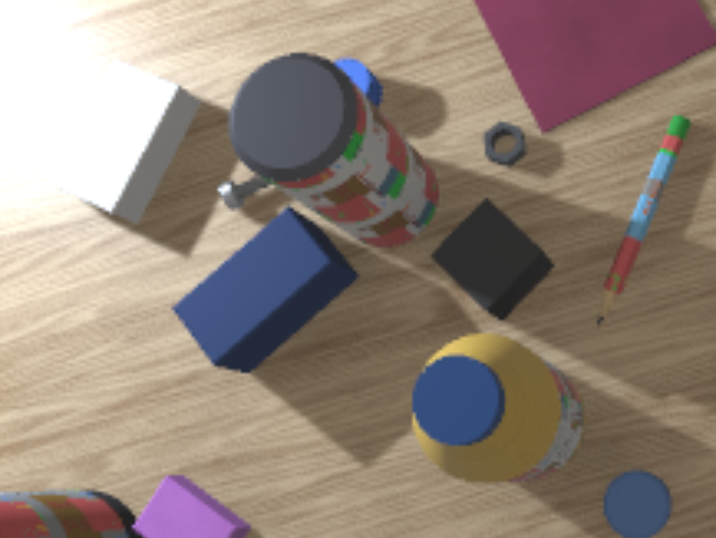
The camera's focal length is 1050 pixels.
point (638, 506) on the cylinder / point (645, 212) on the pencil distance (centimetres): 13.5
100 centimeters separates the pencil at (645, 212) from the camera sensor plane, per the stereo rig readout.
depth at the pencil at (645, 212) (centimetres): 100
